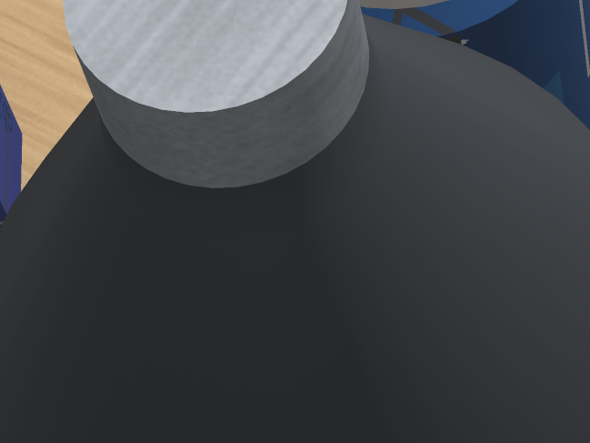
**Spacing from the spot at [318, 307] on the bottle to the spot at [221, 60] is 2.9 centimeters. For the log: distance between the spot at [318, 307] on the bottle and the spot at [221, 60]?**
2.9 centimeters.

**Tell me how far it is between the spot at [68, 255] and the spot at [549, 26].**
19 centimeters.

